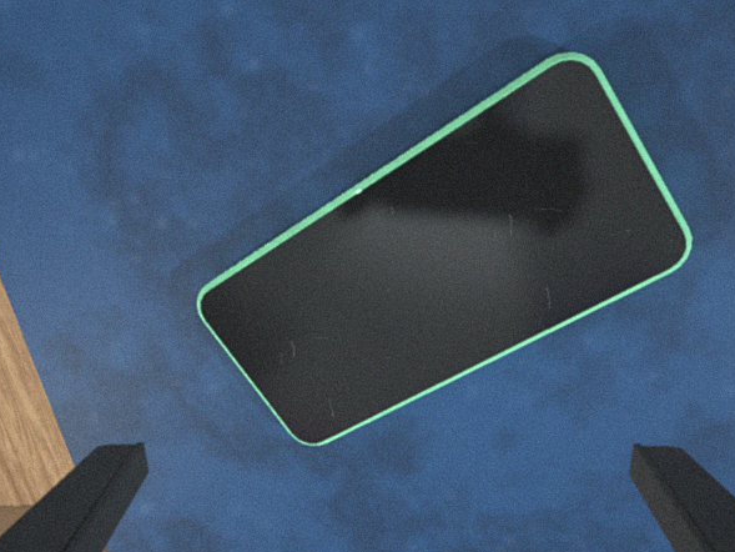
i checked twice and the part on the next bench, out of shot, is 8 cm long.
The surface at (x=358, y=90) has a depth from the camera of 17.4 cm.
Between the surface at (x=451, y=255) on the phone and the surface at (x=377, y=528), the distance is 12.6 cm.
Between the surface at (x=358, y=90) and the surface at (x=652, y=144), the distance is 9.1 cm.
